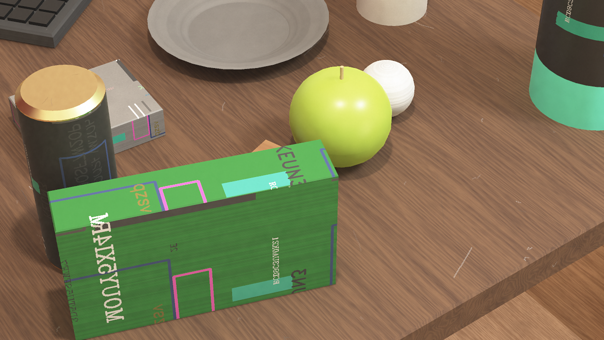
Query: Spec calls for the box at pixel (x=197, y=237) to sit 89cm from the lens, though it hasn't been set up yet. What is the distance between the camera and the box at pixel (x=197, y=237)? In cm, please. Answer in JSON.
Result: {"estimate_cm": 68.7}
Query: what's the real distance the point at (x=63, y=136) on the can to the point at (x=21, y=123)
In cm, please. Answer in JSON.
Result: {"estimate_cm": 2.8}
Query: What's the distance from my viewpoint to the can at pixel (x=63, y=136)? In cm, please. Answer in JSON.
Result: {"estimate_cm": 67.6}
